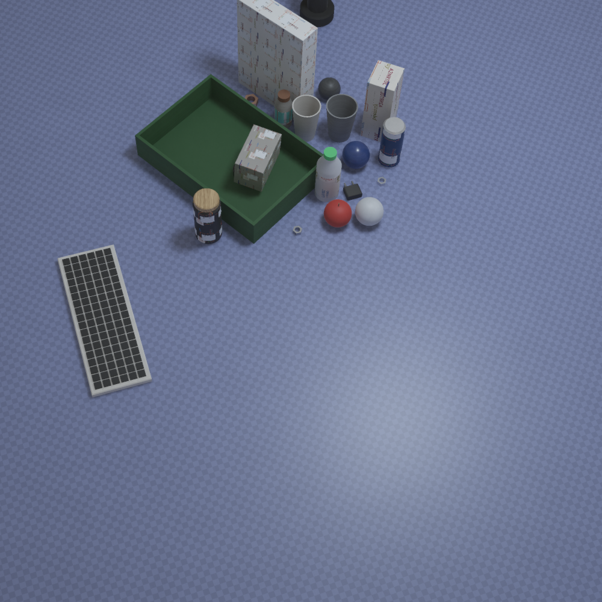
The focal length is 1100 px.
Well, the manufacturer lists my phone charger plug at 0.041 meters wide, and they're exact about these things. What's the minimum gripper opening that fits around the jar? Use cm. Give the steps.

Distance from the camera ≈ 246.4 cm
Endpoints: (194, 216), (221, 215)
Size in pixels = √((221 − 194)² + (216 − 215)²) = 27 px
Physical size = distance from the camera × size in pixels ÷ focal length = 246.4 × 27 ÷ 1100 = 6.0 cm
